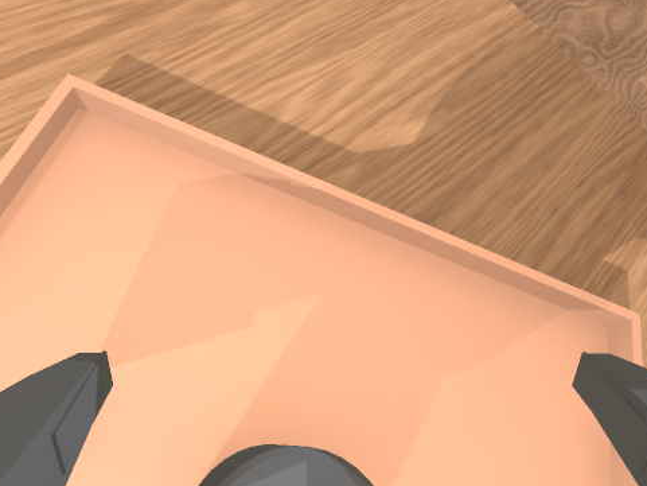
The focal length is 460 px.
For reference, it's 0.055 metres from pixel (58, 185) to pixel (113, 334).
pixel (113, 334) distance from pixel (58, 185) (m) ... 0.055
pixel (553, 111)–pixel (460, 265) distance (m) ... 0.122
